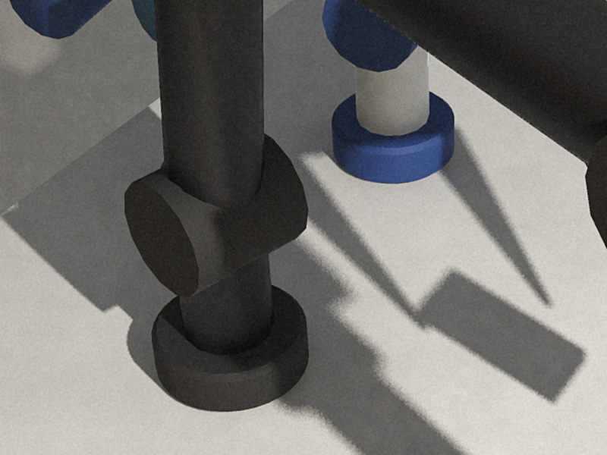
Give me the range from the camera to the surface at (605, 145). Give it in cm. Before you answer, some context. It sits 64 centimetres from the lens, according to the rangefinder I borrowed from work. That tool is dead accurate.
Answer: 64 centimetres
